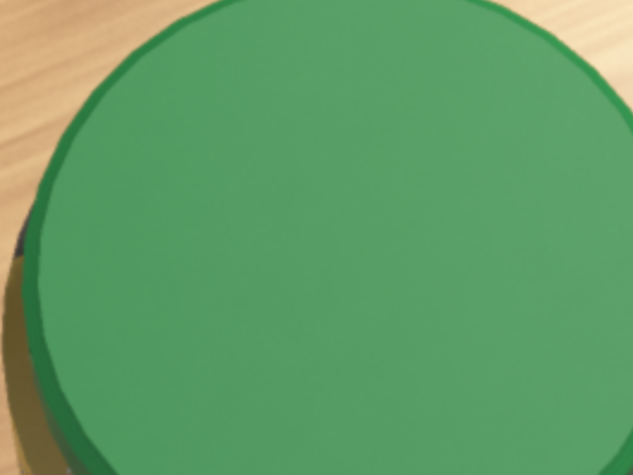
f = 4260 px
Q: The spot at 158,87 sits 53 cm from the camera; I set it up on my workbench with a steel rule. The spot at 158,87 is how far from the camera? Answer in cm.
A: That's given as 53 cm.
